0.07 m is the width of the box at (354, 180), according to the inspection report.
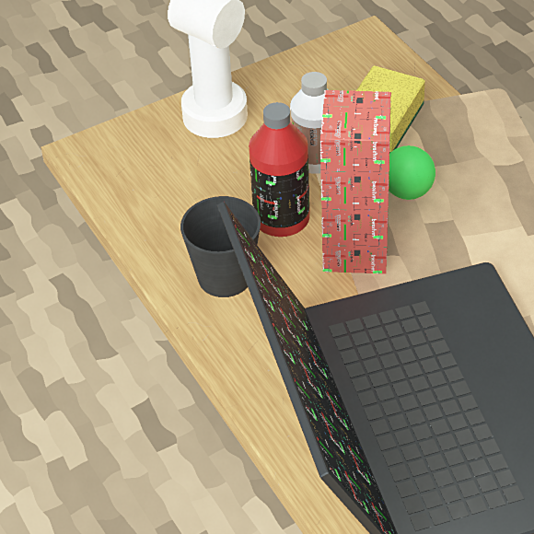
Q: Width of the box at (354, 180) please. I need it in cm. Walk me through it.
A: Physical span = 7.0 cm (your figure)
No estimate is needed, so the answer is 7.0 cm.
